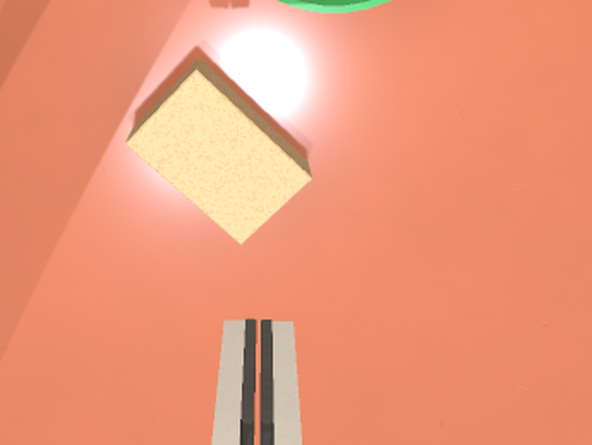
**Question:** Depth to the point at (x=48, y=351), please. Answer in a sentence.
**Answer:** The depth of the point at (x=48, y=351) is 368 mm.

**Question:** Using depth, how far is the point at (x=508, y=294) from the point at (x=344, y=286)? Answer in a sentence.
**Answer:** Going straight from the point at (x=508, y=294) to the point at (x=344, y=286) covers 88 mm.

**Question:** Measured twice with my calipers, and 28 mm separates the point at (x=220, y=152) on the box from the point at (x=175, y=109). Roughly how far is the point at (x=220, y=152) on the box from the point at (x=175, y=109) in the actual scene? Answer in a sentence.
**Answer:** Going straight from the point at (x=220, y=152) on the box to the point at (x=175, y=109) covers 28 mm.

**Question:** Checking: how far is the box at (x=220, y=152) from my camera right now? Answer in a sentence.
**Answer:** The z-distance from the camera to the box at (x=220, y=152) is 305 mm.

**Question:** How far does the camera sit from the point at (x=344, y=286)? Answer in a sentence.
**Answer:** In camera coordinates, the point at (x=344, y=286) has a depth of 370 mm.

